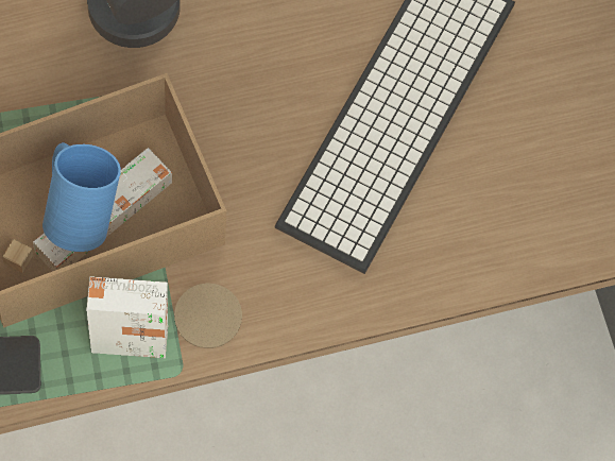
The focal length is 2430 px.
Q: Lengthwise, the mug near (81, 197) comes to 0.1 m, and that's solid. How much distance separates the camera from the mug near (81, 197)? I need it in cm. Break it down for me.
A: Actual size: about 10.0 cm (as stated)
Endpoints: (73, 251), (89, 145)
Size in the image = sqrt((89 - 73)^2 + (251 - 145)^2) = 107 px
Distance from the camera = focal length * actual size / size in the image = 2430 * 10.0 / 107 = 227.1 cm
